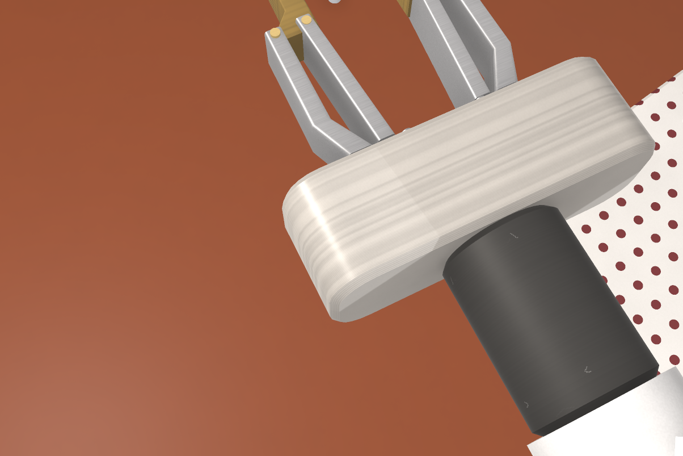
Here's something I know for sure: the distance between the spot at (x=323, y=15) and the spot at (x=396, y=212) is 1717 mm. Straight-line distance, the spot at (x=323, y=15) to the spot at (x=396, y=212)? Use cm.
171.7 centimeters
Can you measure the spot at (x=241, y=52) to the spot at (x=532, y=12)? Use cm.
75.8 centimeters
